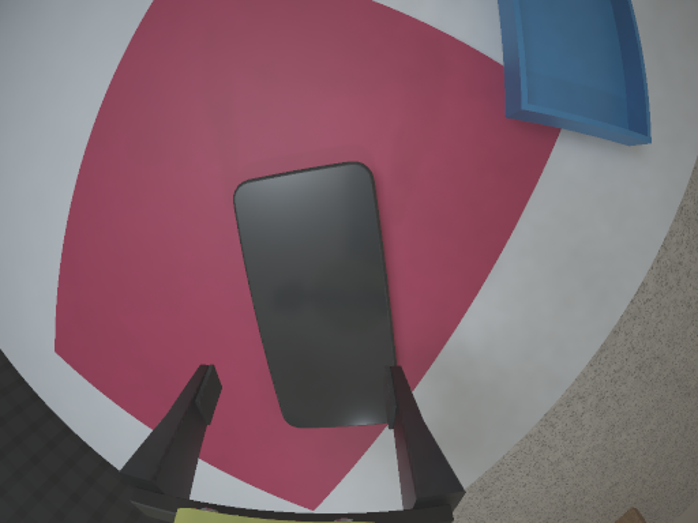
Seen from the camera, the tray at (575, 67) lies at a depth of 0.133m.
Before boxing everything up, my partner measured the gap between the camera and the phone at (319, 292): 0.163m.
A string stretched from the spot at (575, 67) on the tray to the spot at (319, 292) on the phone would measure 0.191m.
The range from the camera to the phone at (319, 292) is 0.163m.
